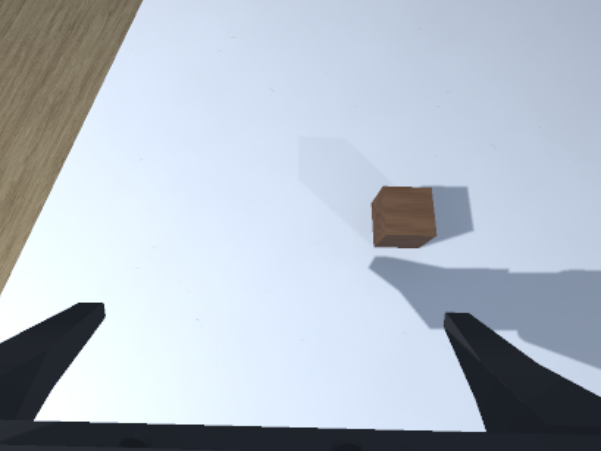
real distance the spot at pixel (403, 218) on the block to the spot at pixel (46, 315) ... 19.3 cm
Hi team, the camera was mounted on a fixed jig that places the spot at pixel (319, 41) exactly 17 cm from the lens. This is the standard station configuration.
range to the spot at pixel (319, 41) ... 17 cm
